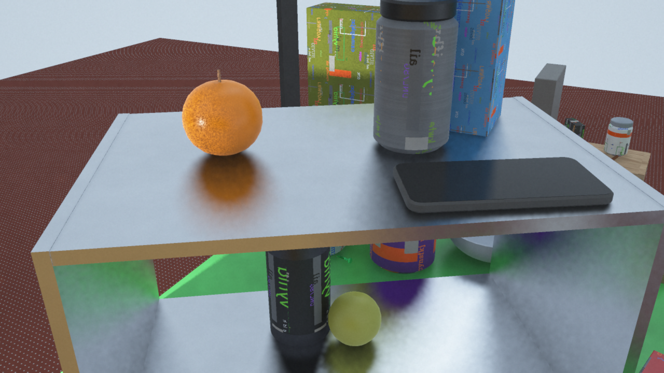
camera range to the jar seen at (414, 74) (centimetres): 46
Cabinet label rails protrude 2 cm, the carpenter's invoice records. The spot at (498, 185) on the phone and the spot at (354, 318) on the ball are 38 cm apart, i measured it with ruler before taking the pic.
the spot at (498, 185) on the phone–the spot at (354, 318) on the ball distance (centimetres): 38
